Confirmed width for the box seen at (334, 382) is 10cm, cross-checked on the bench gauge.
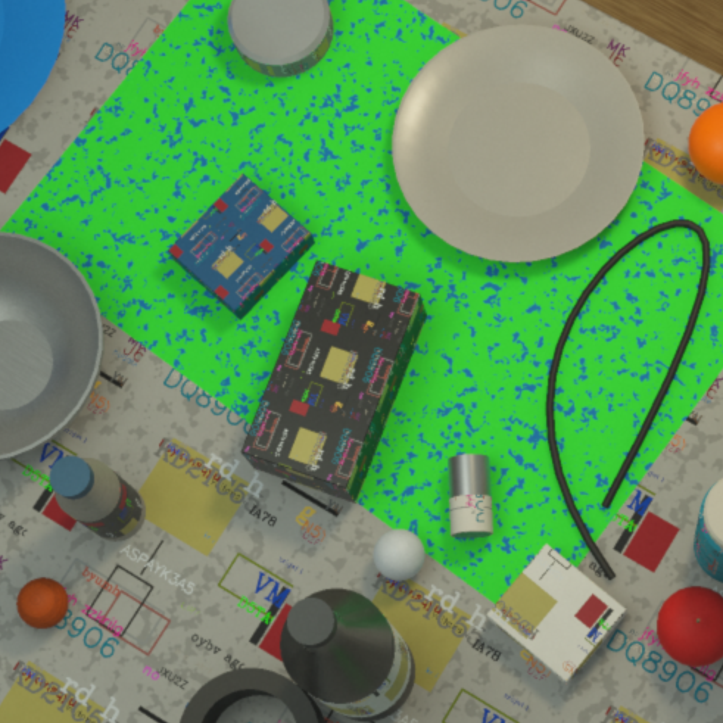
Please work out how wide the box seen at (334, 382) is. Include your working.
Physical size = 10.0 cm, as given
There's nothing to calculate: the width is 10.0 cm.
